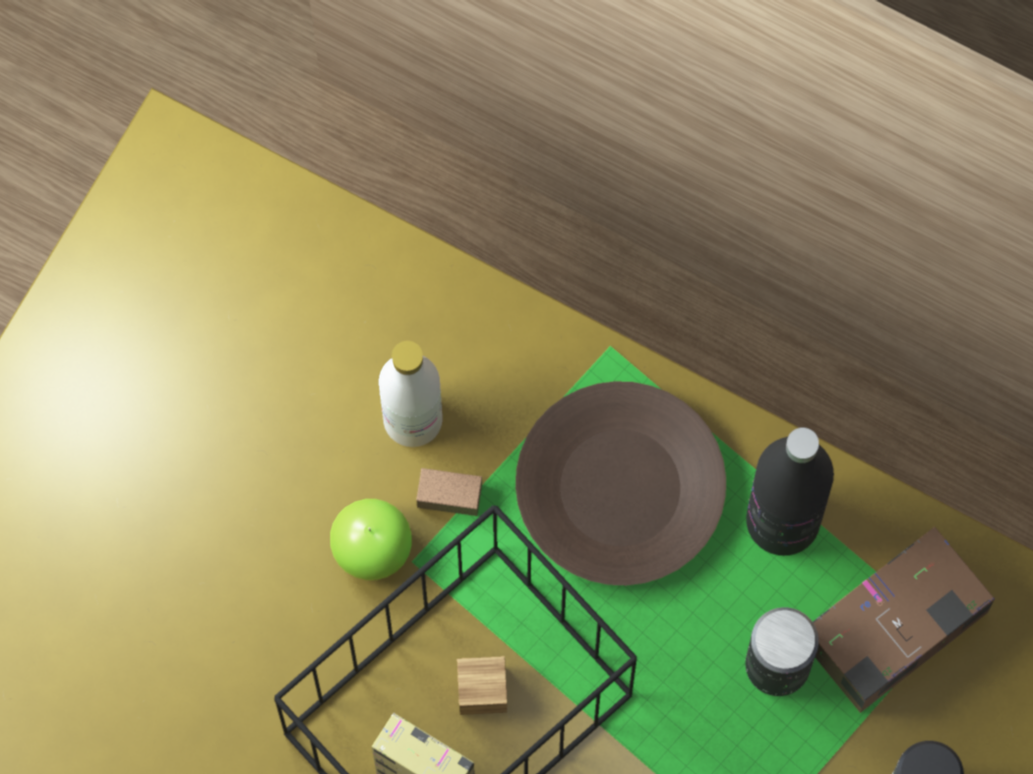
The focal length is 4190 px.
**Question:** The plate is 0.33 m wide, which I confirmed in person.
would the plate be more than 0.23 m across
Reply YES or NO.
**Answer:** YES

